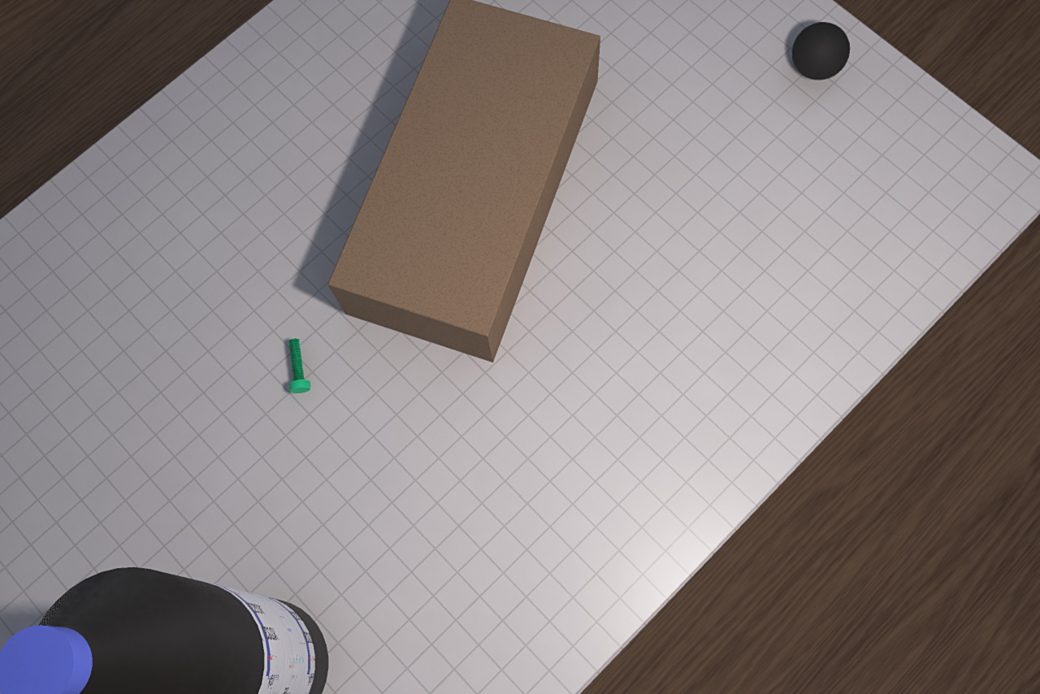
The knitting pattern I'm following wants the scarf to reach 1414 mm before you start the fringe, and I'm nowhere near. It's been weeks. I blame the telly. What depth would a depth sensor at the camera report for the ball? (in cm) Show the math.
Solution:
True size ≈ 4.1 cm
Edge pixels: (792, 51), (849, 51)
Size in the image = 849 - 792 = 57 px
Focal length ≈ 1020 px
Distance from the camera = focal length * true size / size in the image = 1020 * 4.1 / 57 = 73.4 cm
